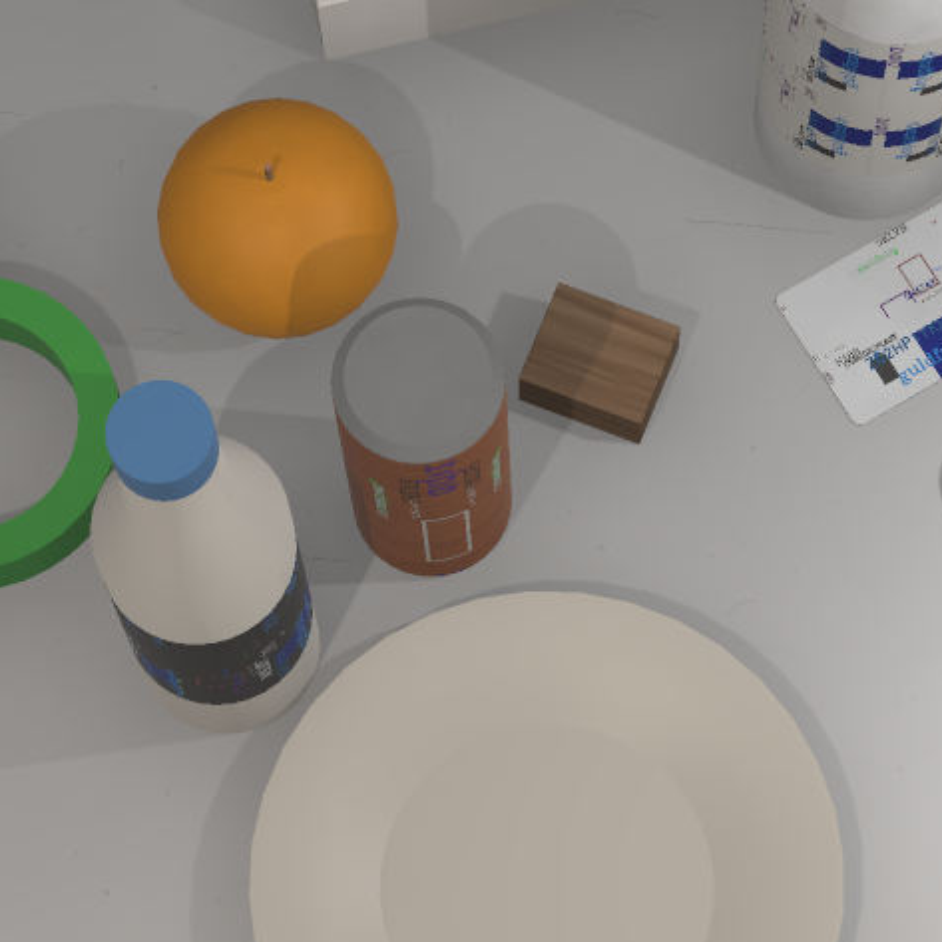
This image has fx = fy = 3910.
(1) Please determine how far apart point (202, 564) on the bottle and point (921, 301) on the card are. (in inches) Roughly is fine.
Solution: 12 inches.
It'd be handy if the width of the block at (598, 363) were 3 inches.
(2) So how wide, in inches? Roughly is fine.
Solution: 2 inches.
